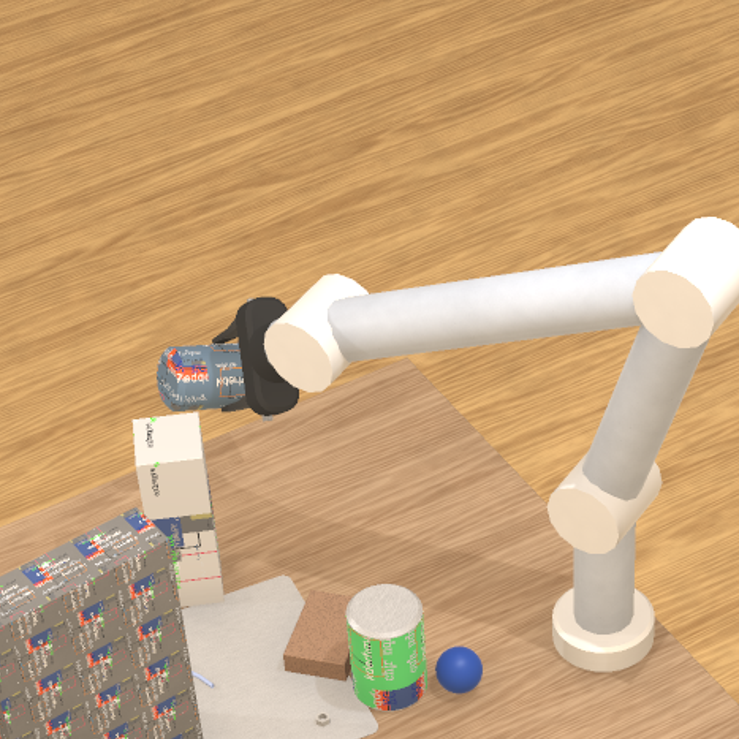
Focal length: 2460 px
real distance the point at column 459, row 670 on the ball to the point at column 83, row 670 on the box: 0.38 metres
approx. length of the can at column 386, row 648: 0.12 metres
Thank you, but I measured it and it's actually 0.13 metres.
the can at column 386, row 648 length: 0.13 metres
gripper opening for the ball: 0.05 metres
